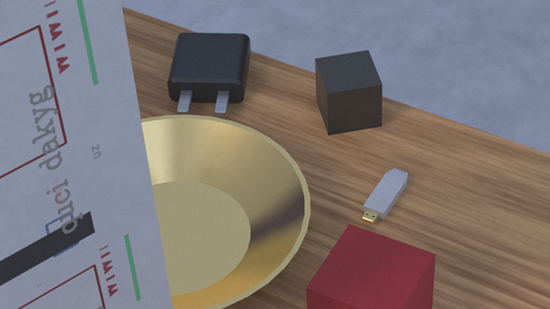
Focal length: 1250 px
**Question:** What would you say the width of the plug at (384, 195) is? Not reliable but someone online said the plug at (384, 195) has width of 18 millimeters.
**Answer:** 14 millimeters.

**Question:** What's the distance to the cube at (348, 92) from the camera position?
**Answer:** 703 millimeters.

